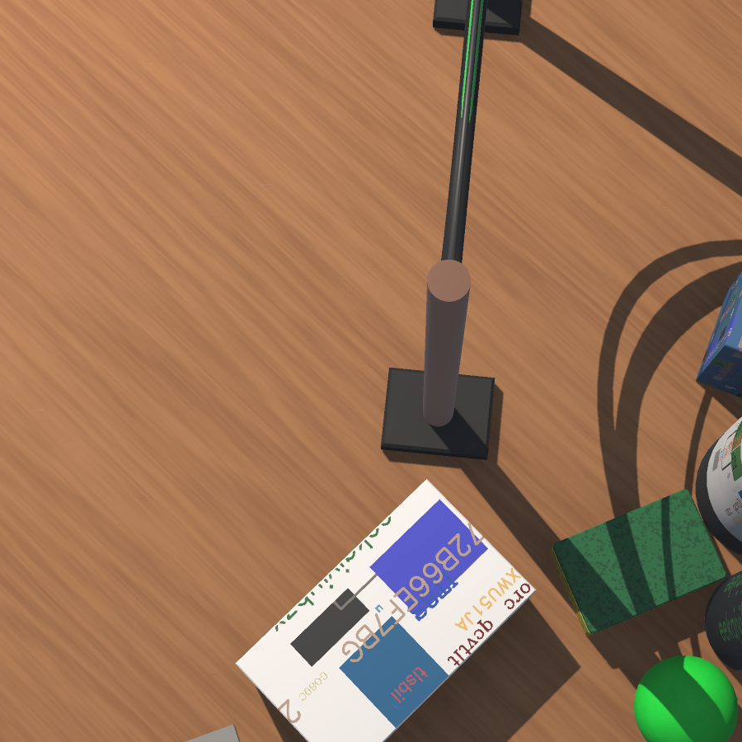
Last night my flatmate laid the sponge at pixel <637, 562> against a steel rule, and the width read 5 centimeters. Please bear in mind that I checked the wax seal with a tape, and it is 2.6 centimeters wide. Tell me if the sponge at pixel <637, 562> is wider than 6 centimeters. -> No
